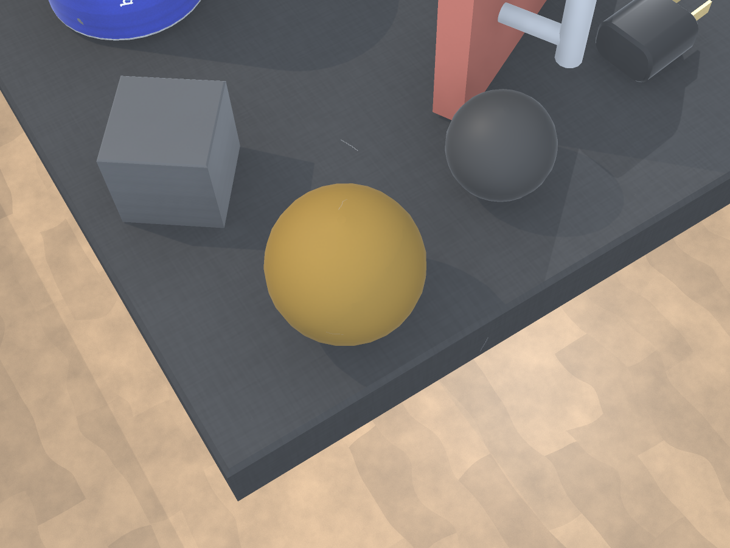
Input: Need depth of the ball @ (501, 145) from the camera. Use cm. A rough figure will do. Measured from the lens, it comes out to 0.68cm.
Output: 0.68cm can't be right. It looks like about 35cm.
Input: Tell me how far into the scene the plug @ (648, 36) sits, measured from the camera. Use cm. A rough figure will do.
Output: The plug @ (648, 36) sits about 40cm away.
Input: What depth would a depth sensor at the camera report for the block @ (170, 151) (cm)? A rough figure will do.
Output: Approximately 35cm.
